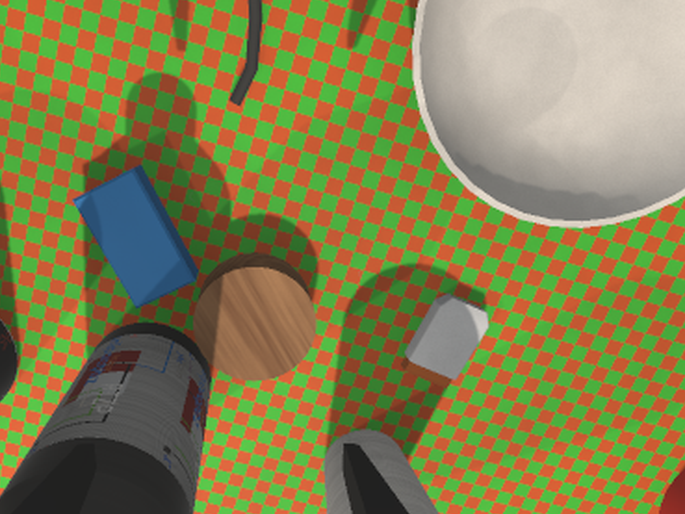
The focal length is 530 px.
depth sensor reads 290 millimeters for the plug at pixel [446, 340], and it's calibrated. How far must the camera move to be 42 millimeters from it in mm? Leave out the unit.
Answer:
248
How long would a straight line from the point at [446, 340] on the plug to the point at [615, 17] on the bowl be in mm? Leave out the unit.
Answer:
167
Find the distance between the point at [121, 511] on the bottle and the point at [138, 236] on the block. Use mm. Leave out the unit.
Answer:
127
